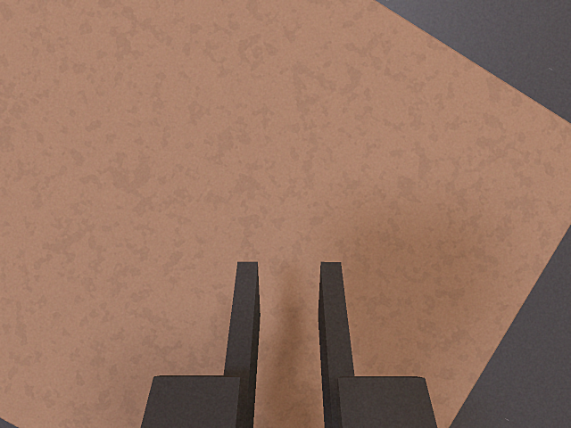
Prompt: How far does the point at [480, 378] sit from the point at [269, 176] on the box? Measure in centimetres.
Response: 13.9 centimetres

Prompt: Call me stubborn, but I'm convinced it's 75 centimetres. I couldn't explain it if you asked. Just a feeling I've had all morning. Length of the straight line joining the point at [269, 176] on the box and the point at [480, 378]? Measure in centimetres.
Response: 13.9 centimetres

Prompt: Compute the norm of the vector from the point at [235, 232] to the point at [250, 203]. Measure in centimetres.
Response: 1.1 centimetres

